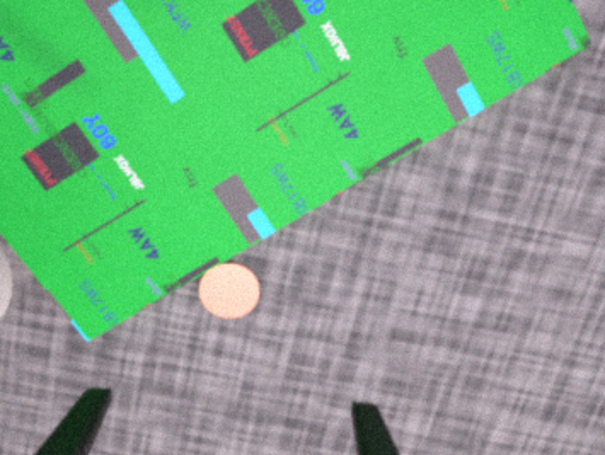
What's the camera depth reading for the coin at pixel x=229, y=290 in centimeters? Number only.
27.4
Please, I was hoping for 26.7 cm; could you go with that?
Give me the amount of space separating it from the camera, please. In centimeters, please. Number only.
27.4
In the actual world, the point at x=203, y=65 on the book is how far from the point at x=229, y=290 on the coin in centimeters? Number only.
9.4
